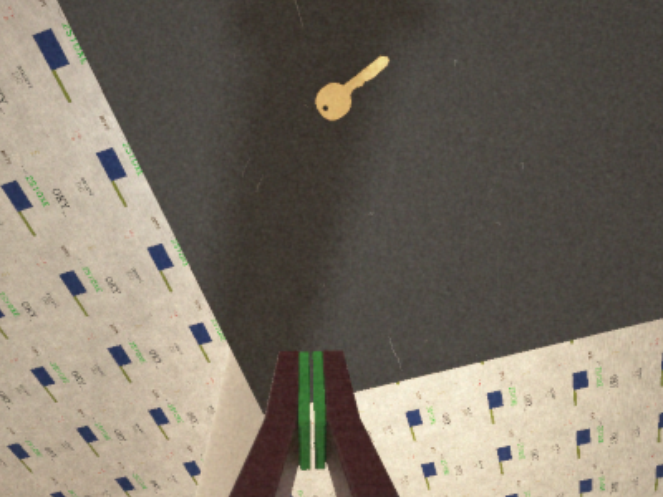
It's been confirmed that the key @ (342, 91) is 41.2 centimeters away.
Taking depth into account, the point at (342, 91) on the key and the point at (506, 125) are 15.7 centimeters apart.
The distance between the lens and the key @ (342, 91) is 41.2 centimeters.
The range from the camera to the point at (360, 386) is 57 centimeters.
